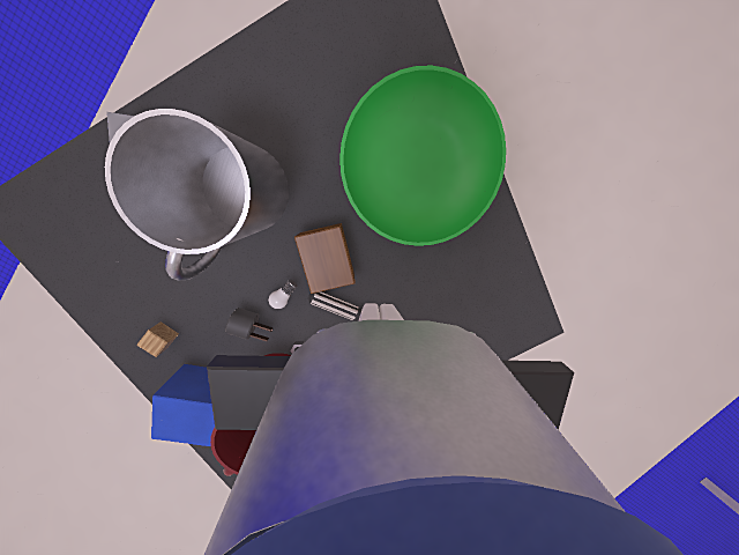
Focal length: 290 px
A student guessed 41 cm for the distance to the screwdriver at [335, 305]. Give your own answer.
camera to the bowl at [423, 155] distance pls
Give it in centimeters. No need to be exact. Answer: 28 cm
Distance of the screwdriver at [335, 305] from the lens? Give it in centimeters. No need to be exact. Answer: 31 cm
